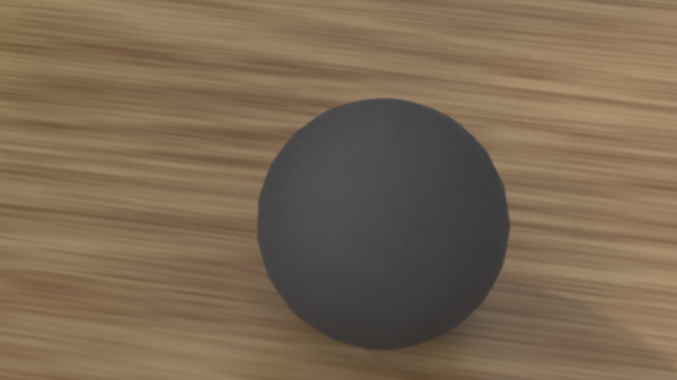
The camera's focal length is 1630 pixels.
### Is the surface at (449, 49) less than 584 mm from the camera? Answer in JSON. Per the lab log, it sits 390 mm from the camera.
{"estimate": true}

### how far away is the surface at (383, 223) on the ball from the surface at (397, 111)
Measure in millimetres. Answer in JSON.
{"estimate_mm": 23}

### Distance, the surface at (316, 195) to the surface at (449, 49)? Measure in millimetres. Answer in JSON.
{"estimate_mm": 119}

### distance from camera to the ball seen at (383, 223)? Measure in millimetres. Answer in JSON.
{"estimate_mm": 276}

